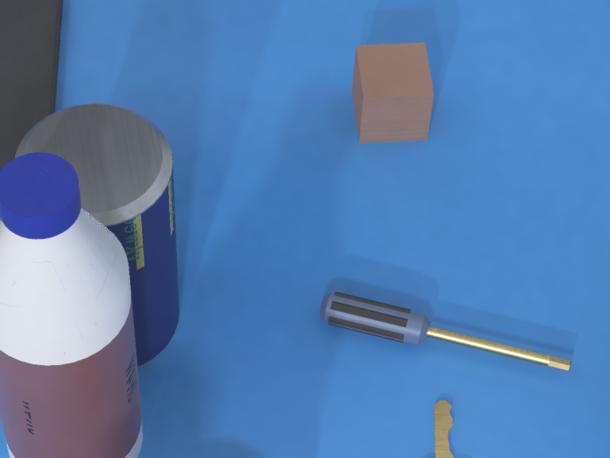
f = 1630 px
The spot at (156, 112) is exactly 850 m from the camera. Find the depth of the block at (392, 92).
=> 817 mm.
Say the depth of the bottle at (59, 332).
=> 613 mm.
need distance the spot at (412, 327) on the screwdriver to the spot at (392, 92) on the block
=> 128 mm.
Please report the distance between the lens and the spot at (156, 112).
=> 850 m can't be right. It looks like about 850 mm.
